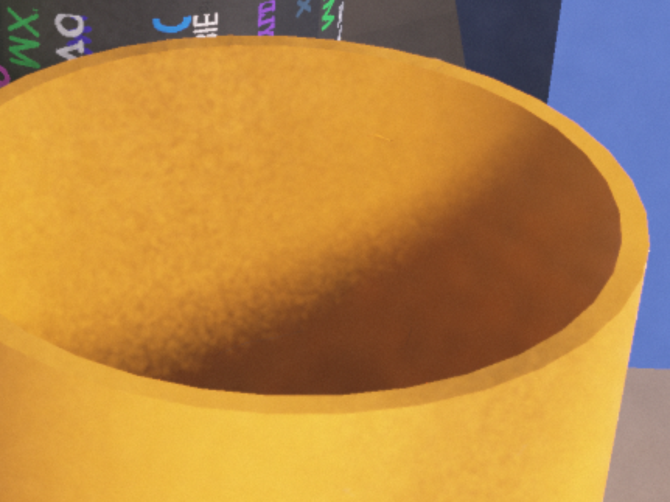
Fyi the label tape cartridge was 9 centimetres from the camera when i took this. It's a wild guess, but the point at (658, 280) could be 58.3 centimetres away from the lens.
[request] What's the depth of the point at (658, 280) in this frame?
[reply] approximately 32.2 centimetres
